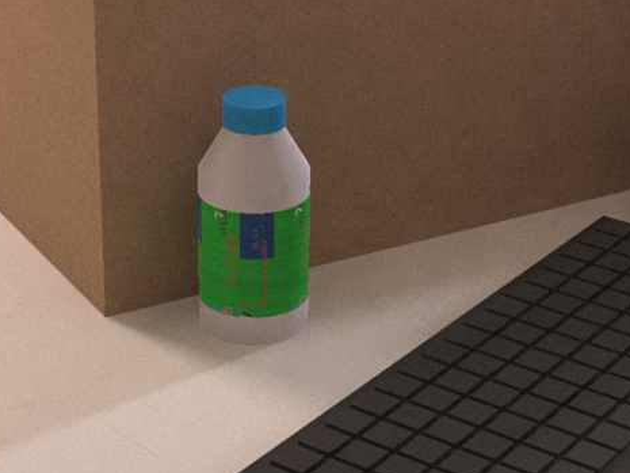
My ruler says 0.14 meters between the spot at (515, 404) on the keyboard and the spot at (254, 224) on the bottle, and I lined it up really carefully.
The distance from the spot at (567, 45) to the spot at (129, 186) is 0.246 meters.
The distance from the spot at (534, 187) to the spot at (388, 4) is 0.148 meters.
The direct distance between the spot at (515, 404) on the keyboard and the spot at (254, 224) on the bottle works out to 0.14 meters.
